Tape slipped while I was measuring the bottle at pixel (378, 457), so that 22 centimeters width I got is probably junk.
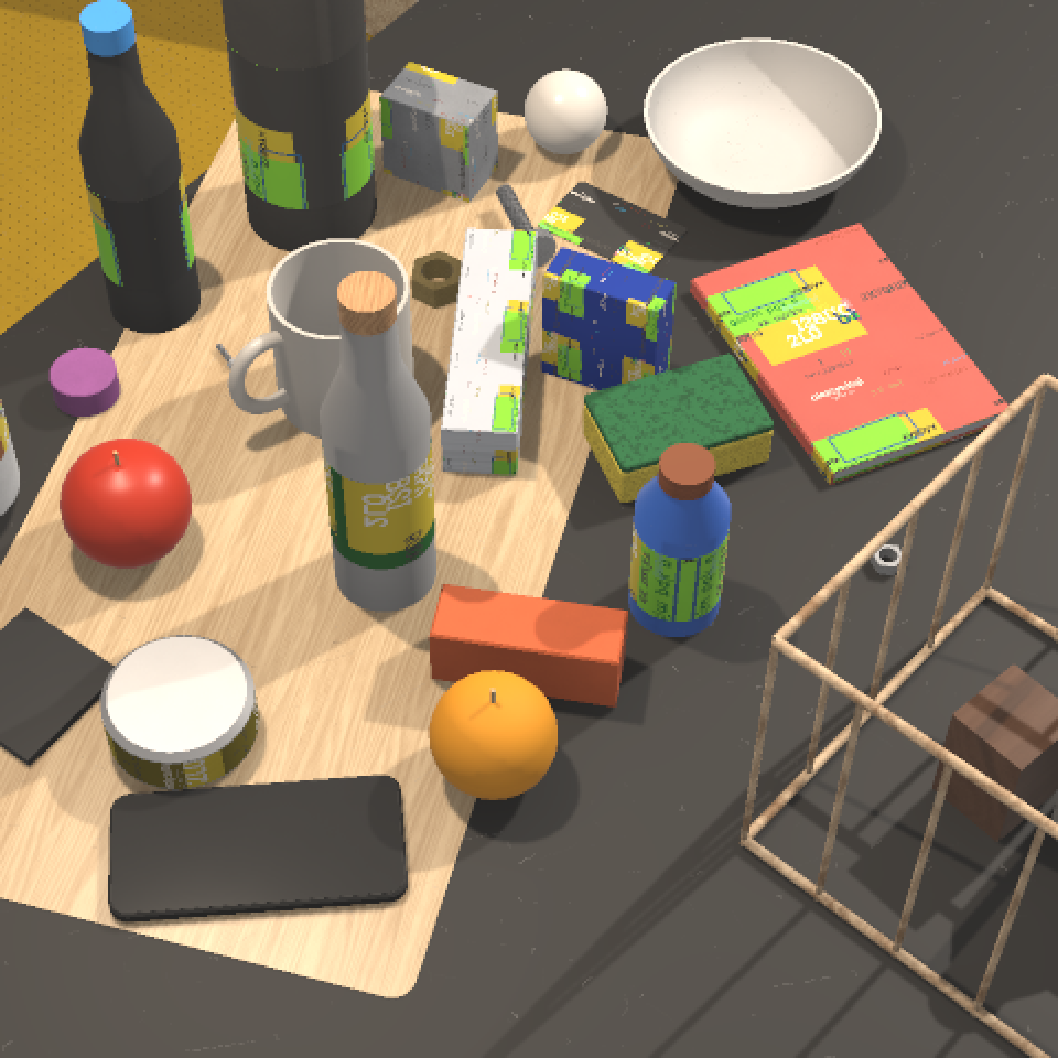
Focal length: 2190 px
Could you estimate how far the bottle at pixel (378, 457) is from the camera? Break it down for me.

Actual size ≈ 5.8 cm
Opposite edges: (322, 446), (429, 436)
Size in the image = √((429 - 322)² + (446 - 436)²) = 107 px
Distance from the camera = focal length · actual size / size in the image = 2190 · 5.8 / 107 = 118.7 cm
